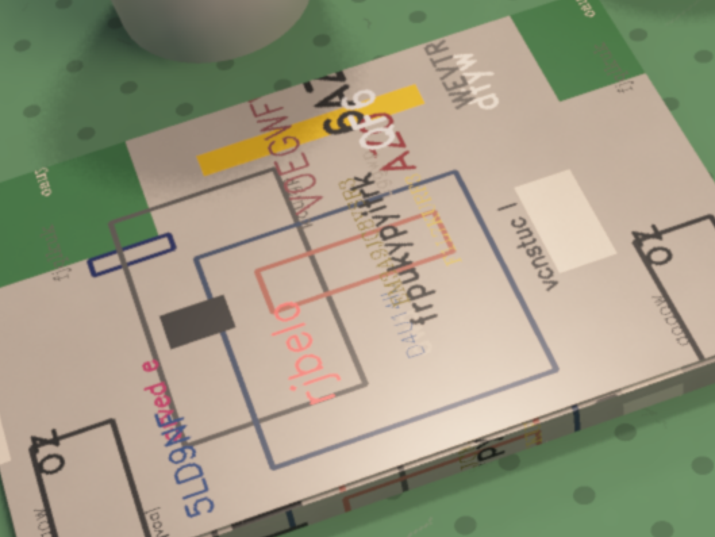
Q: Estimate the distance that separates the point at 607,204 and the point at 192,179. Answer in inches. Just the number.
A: 4.2
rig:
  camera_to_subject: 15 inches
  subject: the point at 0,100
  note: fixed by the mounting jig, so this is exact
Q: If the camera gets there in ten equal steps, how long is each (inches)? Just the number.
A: 1.5
